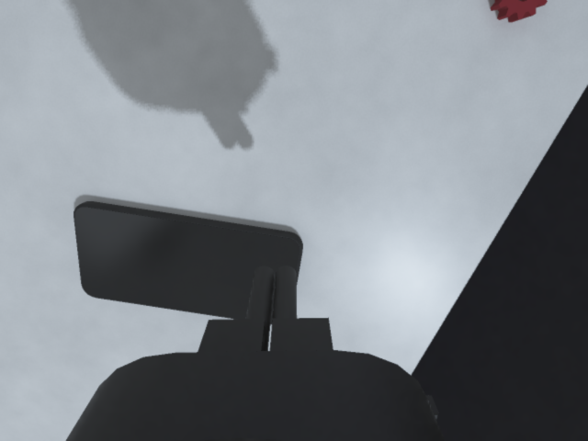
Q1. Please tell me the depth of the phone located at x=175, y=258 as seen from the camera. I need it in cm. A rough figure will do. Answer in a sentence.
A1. Measured from the camera, the phone located at x=175, y=258 is 24 cm away.

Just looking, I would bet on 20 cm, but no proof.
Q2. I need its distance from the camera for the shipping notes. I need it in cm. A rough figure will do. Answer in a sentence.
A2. The range from the camera to the phone located at x=175, y=258 is 24 cm.

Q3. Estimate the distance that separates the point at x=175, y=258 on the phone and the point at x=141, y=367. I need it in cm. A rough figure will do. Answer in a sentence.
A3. A straight line from the point at x=175, y=258 on the phone to the point at x=141, y=367 would be 17 cm long.

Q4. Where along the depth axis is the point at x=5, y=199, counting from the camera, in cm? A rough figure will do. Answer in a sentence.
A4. The camera depth at the point at x=5, y=199 is 24 cm.

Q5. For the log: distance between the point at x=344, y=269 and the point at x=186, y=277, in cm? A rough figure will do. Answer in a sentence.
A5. The 3D distance between the point at x=344, y=269 and the point at x=186, y=277 comes to 11 cm.

